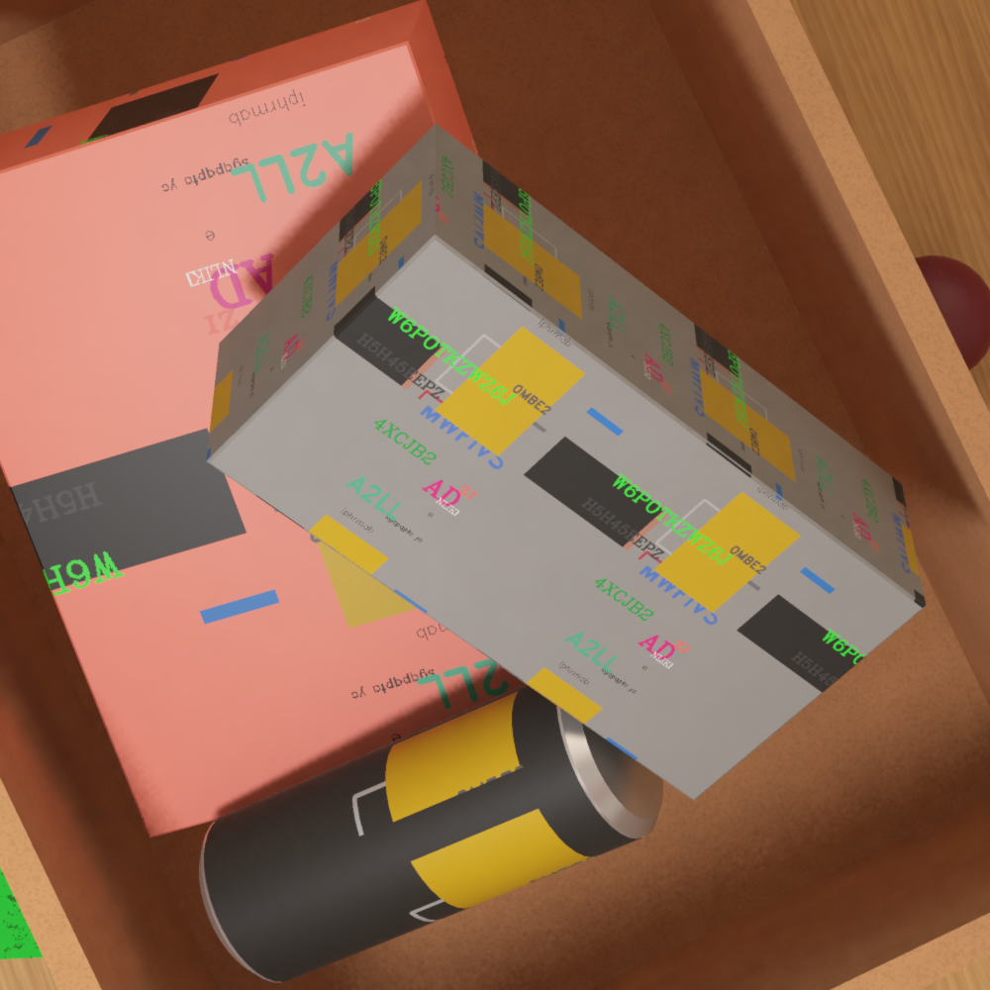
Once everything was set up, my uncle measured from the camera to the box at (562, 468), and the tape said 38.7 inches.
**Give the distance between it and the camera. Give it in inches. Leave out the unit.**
38.7

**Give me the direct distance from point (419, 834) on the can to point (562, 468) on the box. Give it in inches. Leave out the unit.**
5.9

